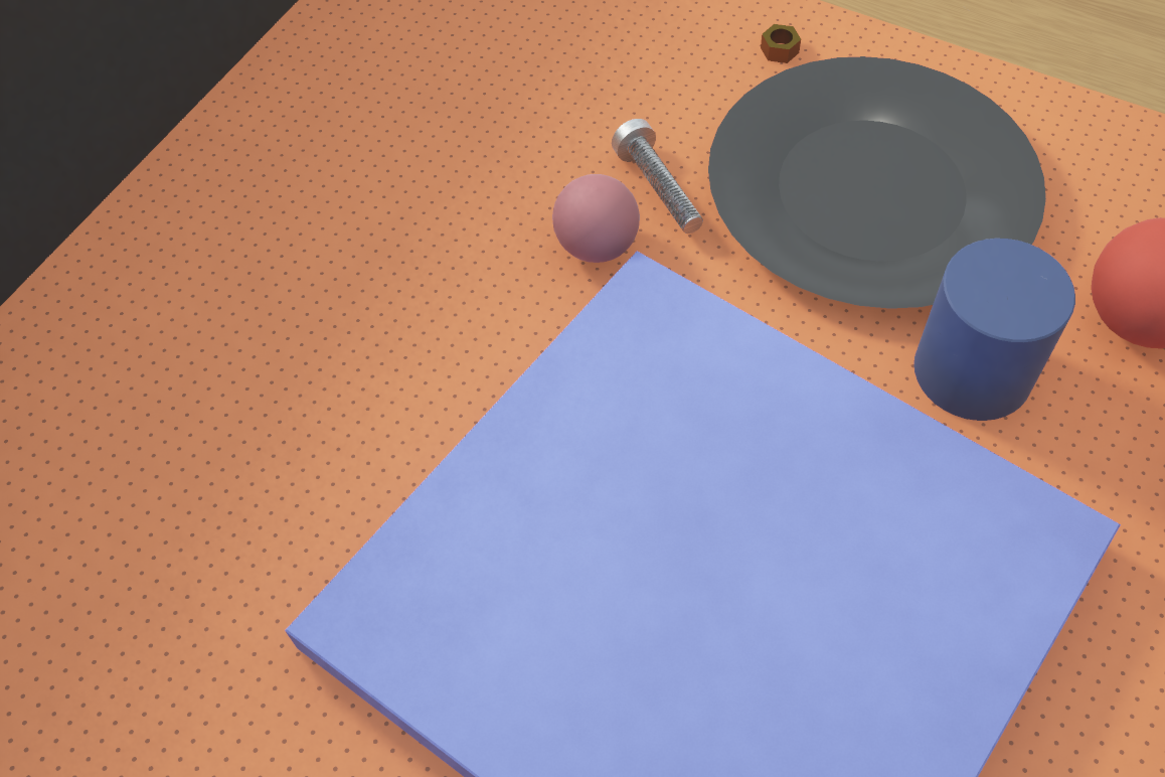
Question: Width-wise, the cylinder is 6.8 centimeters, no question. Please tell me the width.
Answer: 6.8 centimeters

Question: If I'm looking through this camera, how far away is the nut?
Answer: around 84.5 centimeters

